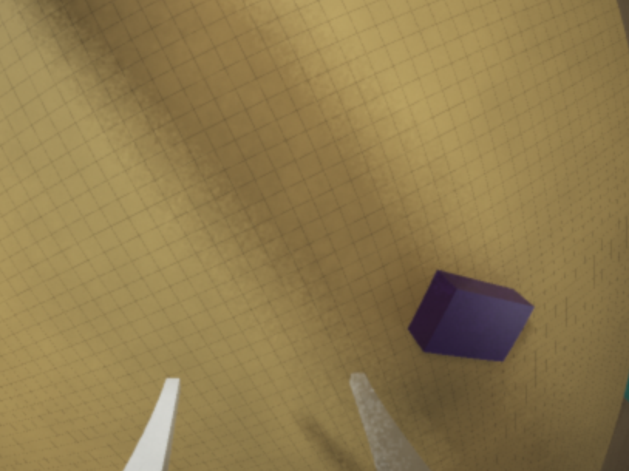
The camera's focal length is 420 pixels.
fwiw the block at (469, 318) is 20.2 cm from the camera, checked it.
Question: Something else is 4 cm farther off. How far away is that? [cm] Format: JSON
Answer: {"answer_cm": 24.2}

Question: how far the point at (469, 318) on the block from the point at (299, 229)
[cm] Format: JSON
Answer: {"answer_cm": 9.9}

